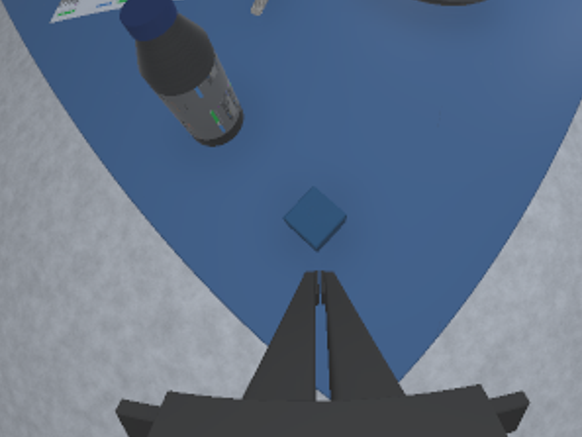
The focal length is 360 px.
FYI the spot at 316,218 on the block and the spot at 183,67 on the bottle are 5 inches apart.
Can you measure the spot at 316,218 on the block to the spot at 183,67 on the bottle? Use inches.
5 inches.
